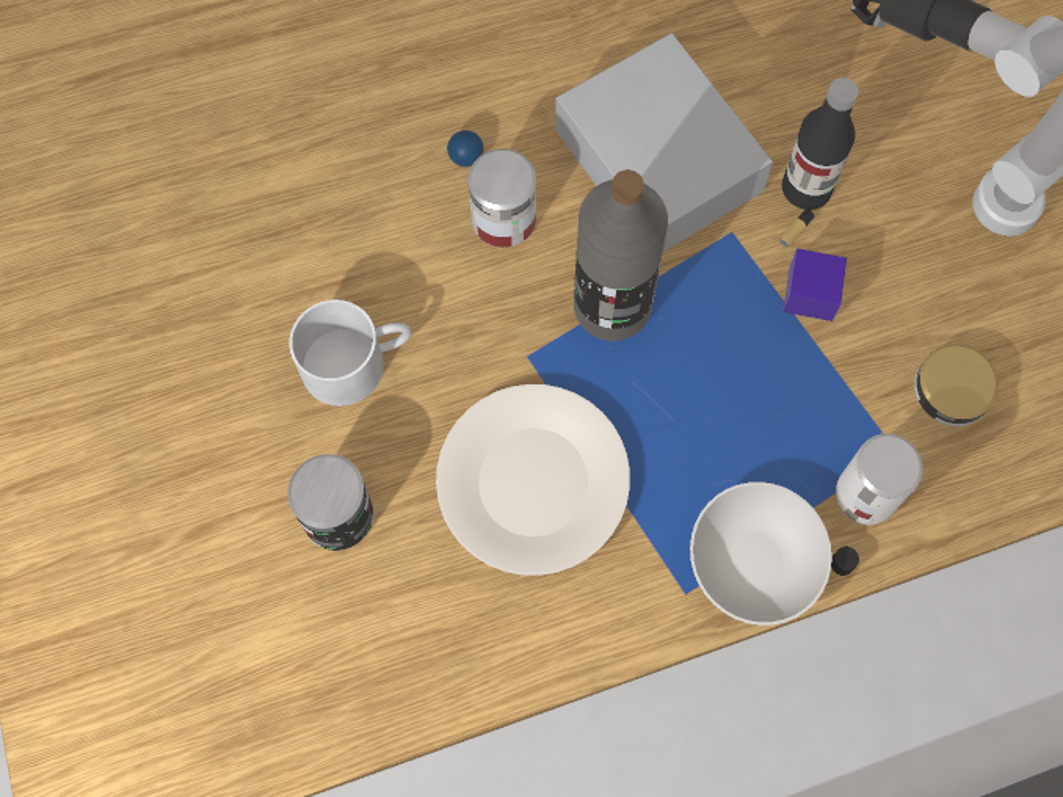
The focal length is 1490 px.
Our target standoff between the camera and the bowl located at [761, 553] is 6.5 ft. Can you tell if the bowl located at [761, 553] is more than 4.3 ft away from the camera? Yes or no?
yes
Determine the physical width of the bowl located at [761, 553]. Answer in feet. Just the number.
0.5
